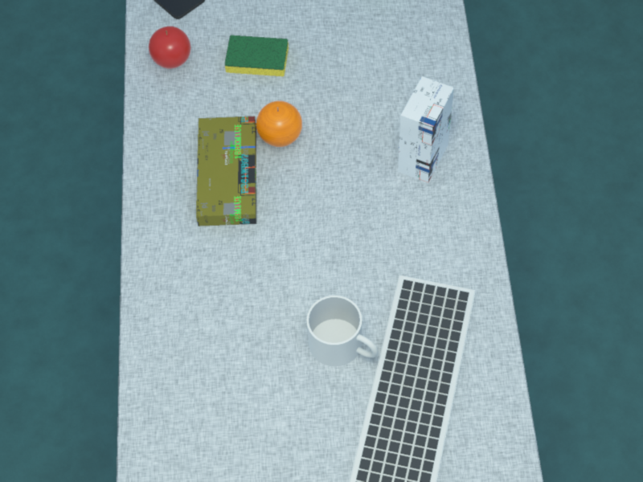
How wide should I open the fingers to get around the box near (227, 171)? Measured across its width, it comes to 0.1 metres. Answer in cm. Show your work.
Physical span ≈ 10.0 cm (as stated)
No estimate is needed, so the answer is 10.0 cm.
